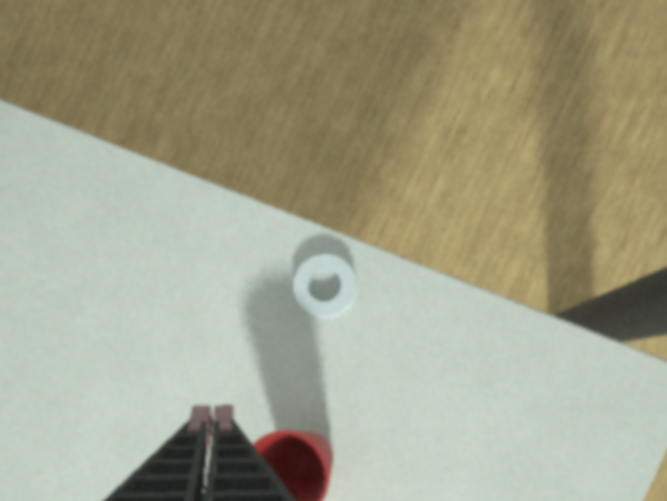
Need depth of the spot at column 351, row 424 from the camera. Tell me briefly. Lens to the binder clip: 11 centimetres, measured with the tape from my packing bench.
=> Somewhere near 52.8 centimetres.
